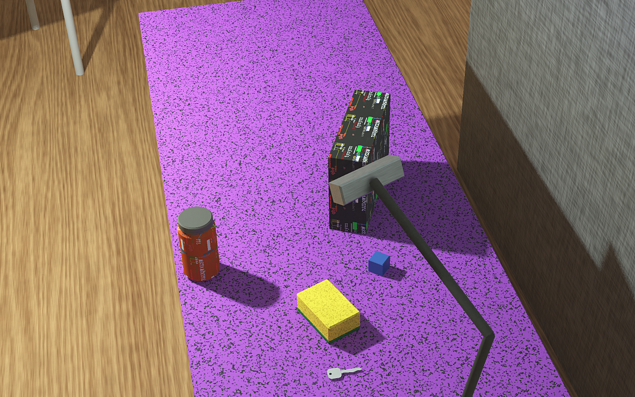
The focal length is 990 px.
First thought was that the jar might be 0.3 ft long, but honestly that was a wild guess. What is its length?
0.4 ft
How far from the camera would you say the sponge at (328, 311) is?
5 ft
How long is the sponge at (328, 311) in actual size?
0.3 ft
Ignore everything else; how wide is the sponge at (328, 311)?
0.2 ft
